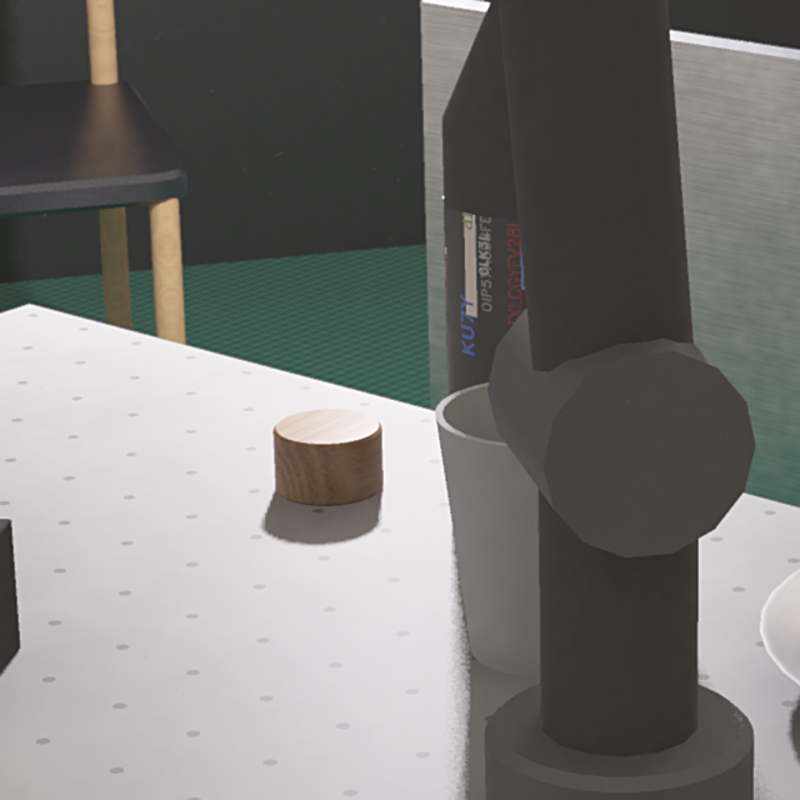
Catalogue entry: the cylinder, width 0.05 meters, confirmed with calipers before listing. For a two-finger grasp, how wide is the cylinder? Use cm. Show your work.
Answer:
True size = 5.0 cm (given)
There's nothing to calculate: the width is 5.0 cm.
